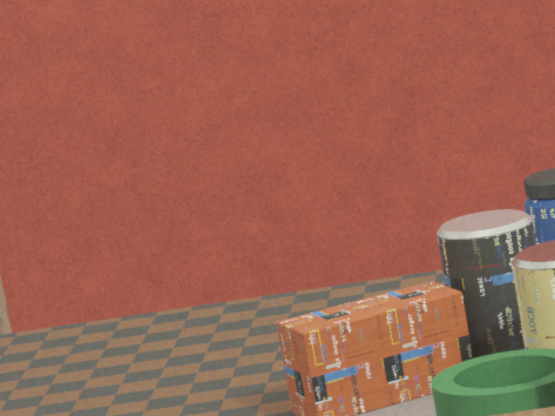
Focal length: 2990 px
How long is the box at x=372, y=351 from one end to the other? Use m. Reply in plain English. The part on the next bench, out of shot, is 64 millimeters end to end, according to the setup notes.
Estimated 0.14 meters.
